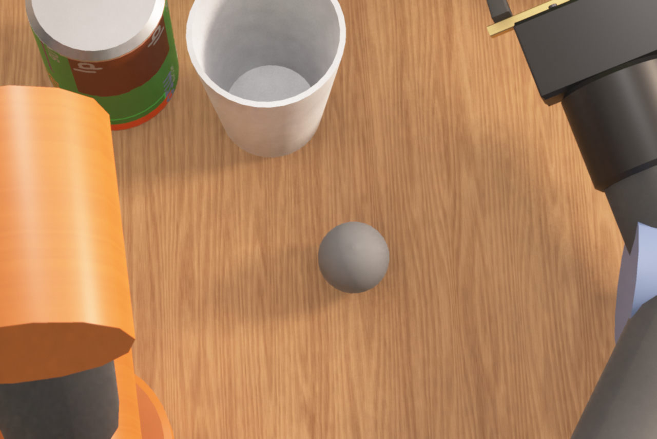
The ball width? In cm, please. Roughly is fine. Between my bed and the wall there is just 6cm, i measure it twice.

4

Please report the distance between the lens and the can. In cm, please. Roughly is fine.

96

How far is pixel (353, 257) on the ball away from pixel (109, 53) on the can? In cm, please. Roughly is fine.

17

